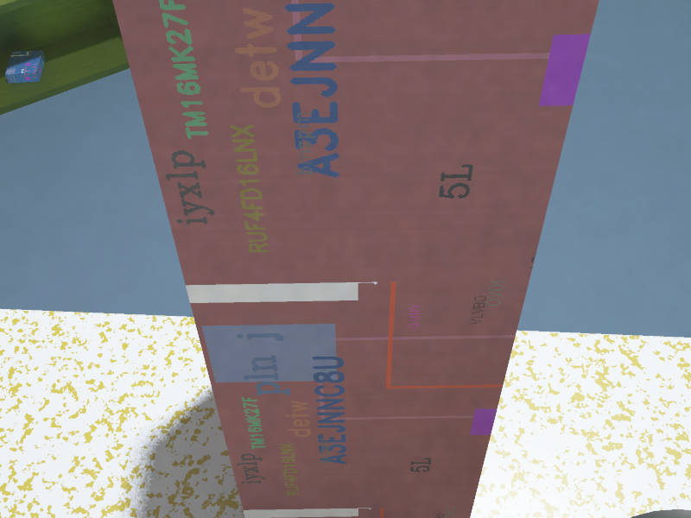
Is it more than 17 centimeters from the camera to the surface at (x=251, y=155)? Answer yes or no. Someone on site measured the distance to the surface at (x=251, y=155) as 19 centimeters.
yes
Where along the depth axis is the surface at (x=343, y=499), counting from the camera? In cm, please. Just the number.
33
